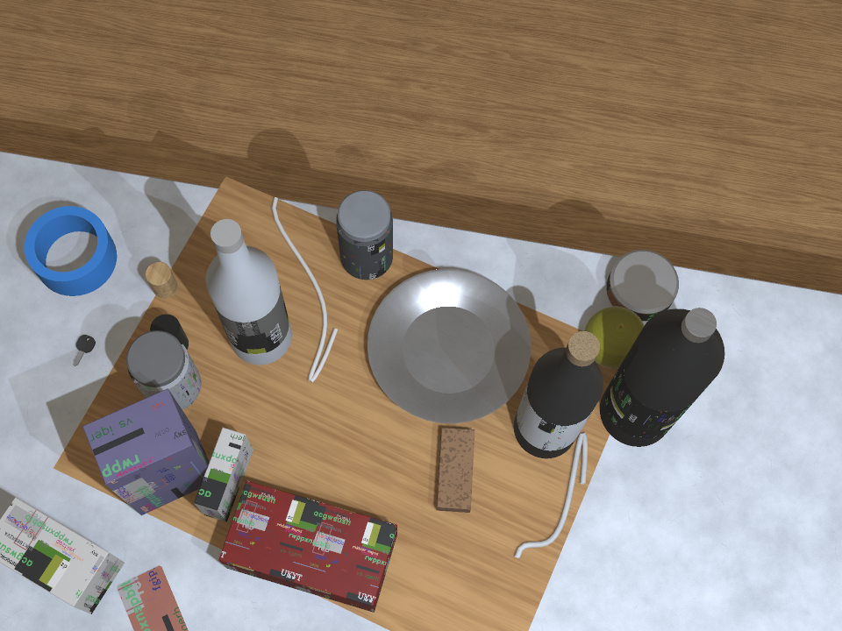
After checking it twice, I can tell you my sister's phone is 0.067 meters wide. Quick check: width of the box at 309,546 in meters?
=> 0.1
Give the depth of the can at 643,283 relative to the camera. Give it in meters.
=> 1.38
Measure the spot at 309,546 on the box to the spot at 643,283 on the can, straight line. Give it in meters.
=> 0.51
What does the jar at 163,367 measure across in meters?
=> 0.07
